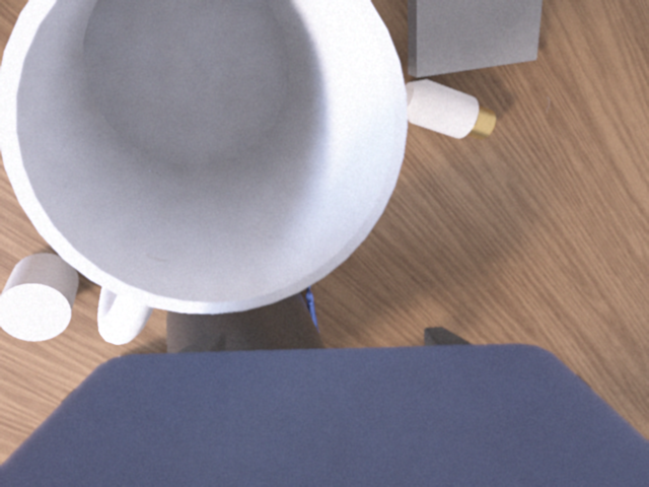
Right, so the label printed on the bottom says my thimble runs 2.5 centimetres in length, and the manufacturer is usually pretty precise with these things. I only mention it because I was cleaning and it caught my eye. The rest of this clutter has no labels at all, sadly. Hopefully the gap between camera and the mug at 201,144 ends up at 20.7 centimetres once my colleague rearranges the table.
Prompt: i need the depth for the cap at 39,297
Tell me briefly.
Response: Approximately 20.3 centimetres.

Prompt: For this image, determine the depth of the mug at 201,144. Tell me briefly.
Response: The camera is 21.8 centimetres from the mug at 201,144.

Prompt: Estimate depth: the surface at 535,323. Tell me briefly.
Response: Roughly 32.5 centimetres from the viewpoint.

